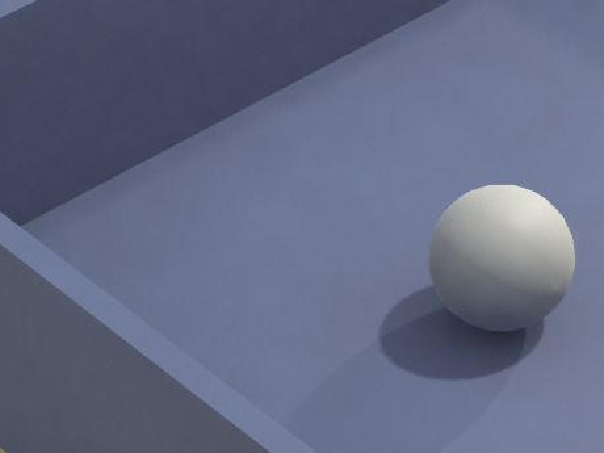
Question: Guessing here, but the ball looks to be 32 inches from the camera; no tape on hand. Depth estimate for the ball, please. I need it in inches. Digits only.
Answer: 29.8

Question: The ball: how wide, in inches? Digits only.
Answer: 1.5

